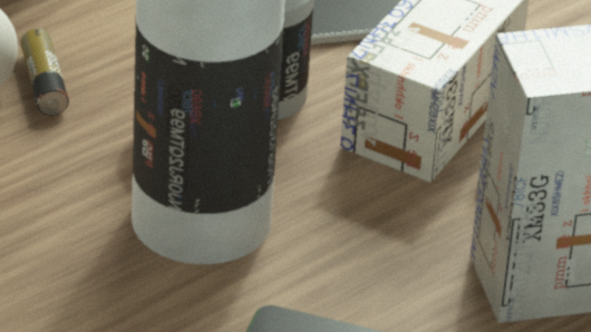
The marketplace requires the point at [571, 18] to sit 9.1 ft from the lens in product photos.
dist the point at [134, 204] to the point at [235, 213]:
0.2 ft
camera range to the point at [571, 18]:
6.7 ft
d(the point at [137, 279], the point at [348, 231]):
0.5 ft
